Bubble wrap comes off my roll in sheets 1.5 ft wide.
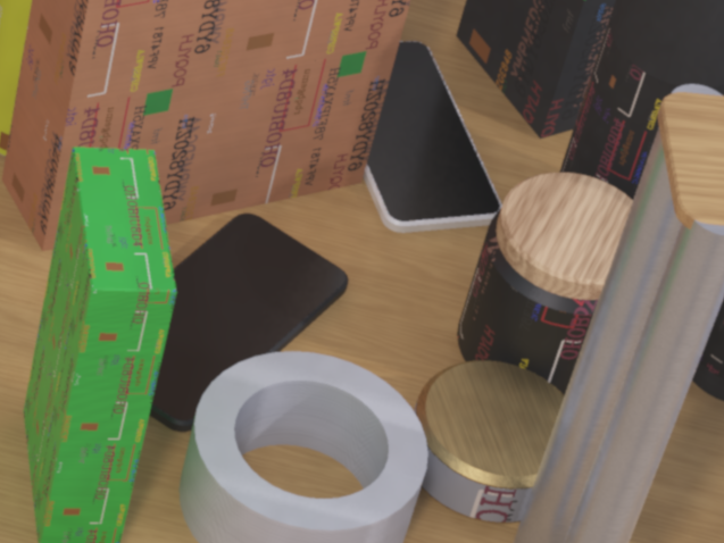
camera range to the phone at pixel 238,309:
6 ft
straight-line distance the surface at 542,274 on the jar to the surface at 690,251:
1 ft
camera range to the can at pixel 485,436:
6 ft
